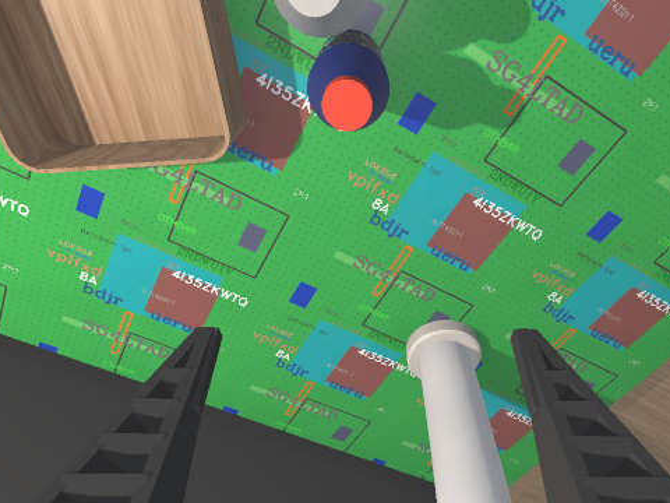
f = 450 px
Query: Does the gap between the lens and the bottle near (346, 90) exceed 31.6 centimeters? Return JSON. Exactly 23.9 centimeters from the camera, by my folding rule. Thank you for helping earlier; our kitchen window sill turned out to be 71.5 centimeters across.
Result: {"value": false}
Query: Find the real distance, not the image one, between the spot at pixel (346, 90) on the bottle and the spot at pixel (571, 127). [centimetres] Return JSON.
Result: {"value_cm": 23.4}
